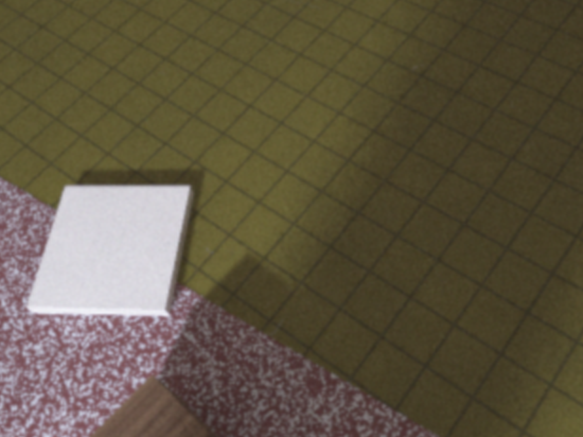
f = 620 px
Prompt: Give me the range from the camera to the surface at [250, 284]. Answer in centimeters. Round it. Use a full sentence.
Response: Seen from the camera, the surface at [250, 284] lies at a depth of 30 cm.

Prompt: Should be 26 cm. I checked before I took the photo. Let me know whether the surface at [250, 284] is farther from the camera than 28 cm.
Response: Nope.

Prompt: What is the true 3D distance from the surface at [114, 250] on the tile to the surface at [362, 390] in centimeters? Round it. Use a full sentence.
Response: The vector from the surface at [114, 250] on the tile to the surface at [362, 390] has a length of 12 cm.

